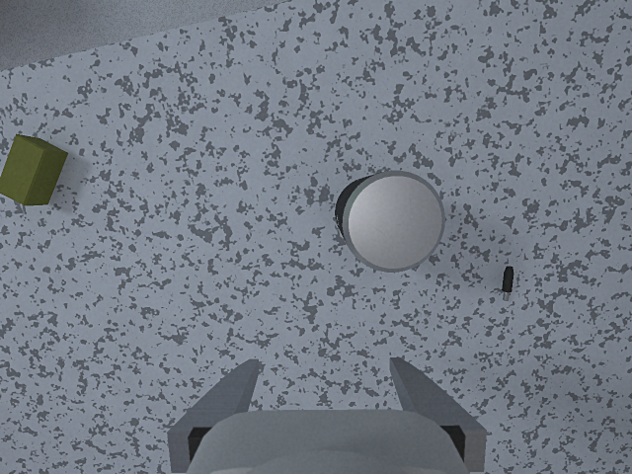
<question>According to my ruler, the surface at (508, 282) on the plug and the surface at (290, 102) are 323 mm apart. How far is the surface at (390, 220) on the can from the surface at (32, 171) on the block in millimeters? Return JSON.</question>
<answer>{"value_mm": 369}</answer>
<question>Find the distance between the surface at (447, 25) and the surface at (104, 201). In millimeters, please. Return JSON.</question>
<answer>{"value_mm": 428}</answer>
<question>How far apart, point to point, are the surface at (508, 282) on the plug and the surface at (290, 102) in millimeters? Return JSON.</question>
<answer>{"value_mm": 323}</answer>
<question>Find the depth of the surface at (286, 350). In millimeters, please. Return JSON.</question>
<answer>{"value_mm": 376}</answer>
